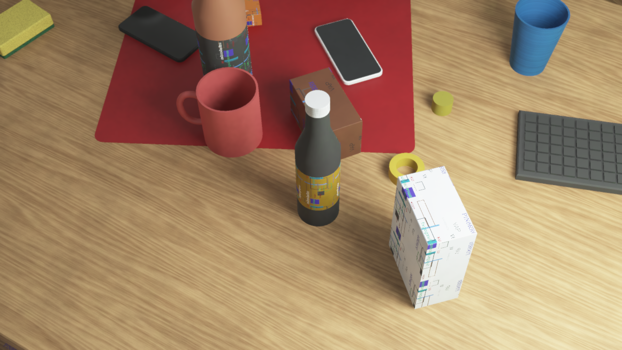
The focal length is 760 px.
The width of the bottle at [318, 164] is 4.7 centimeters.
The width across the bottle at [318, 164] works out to 4.7 centimeters.
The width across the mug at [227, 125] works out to 8.2 centimeters.
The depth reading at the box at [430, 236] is 71 centimeters.
